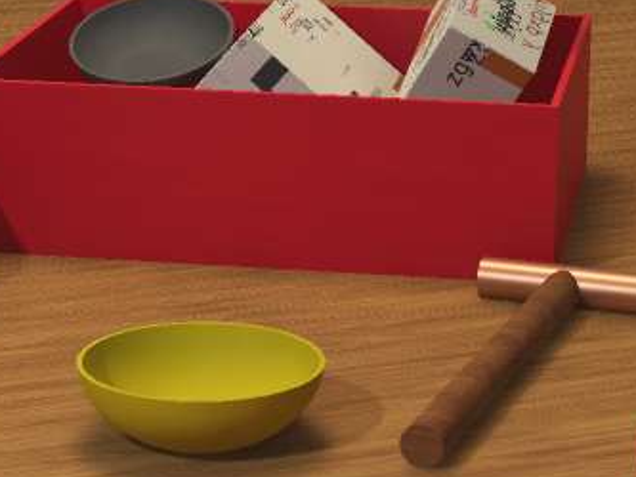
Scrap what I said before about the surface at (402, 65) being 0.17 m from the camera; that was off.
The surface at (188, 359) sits 1.59 m from the camera.
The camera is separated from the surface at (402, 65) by 2.1 m.
